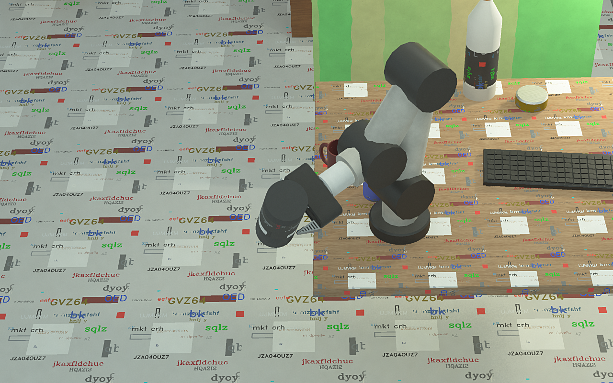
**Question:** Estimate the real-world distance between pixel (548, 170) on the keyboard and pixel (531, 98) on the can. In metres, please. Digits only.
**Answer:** 0.27

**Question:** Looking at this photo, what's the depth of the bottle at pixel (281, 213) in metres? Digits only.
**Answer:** 2.43

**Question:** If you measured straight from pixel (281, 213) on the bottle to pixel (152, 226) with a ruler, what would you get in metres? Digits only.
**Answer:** 1.44

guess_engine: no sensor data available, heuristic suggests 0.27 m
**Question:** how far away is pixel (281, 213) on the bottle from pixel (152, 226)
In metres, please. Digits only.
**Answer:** 1.44

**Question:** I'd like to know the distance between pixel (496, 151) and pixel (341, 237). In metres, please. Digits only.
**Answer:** 0.49

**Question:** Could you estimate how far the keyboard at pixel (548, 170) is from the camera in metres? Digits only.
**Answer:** 2.94

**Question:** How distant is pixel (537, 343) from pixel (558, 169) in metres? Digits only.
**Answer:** 0.66

